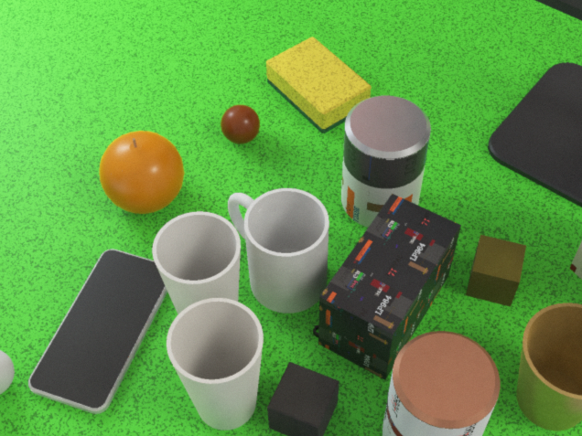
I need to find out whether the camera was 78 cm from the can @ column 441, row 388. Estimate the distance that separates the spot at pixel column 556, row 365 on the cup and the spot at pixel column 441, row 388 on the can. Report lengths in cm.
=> 16.6 cm
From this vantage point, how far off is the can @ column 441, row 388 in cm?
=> Around 57.4 cm.
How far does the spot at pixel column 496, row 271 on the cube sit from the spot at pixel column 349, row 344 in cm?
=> About 14.2 cm, straight-line.
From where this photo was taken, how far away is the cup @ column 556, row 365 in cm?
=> Looks like 69.2 cm.
